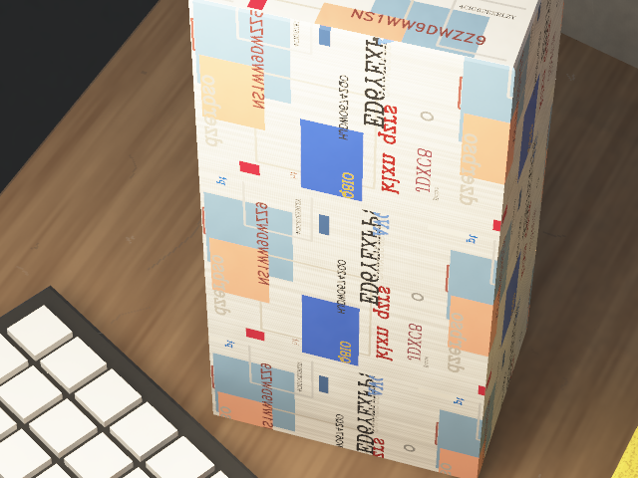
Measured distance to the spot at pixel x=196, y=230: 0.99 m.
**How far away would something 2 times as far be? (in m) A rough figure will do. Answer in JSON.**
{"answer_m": 1.98}

